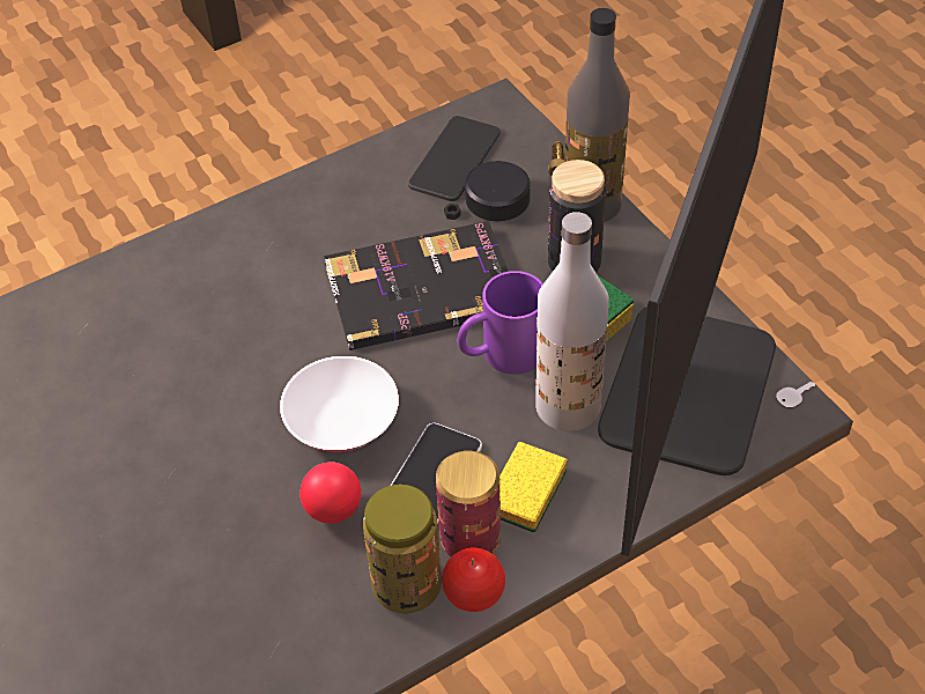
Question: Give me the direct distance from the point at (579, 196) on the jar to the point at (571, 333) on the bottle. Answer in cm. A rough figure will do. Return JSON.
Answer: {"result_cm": 23}

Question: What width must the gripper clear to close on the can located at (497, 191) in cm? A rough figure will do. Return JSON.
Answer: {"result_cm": 8}

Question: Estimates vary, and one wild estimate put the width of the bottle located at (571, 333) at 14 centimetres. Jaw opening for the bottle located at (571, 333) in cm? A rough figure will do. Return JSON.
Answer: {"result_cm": 7}

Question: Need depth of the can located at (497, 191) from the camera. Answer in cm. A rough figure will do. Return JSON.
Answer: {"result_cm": 185}

